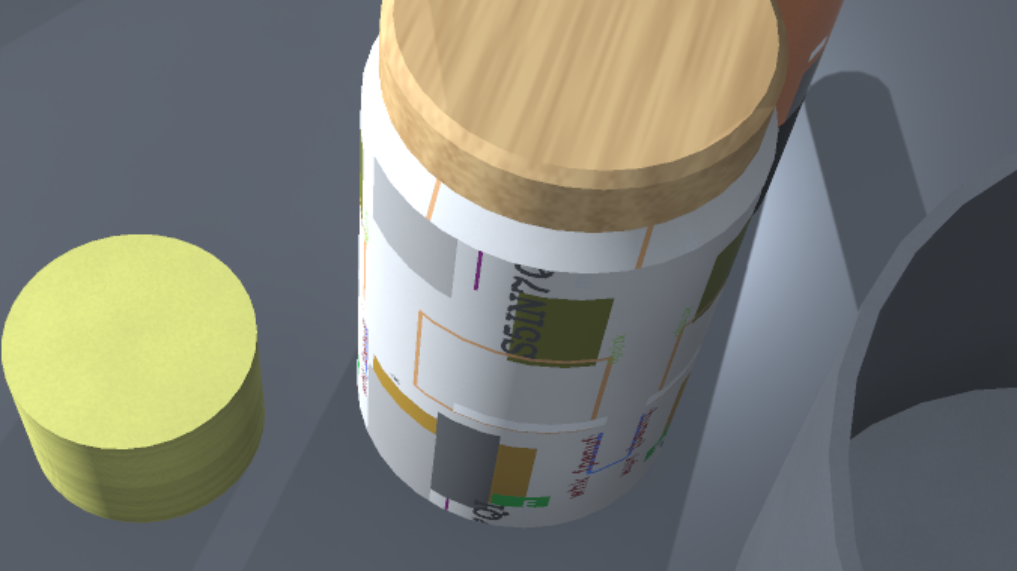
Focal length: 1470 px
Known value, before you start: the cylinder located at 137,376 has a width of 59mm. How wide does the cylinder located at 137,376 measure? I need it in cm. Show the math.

Real span ~ 5.9 cm (given)
Answer: 5.9 cm
